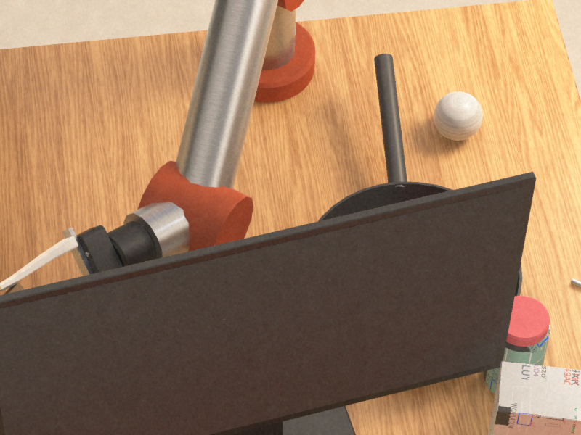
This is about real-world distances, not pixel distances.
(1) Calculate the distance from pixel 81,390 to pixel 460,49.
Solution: 0.79 m
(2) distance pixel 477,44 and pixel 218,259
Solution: 0.79 m
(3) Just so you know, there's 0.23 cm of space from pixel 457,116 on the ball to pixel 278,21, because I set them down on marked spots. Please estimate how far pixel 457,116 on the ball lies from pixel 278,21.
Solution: Roughly 0.23 m. The 0.23 cm figure must have the wrong number or unit.
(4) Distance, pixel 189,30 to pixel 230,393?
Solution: 1.56 m
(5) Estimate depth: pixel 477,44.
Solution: 2.52 m
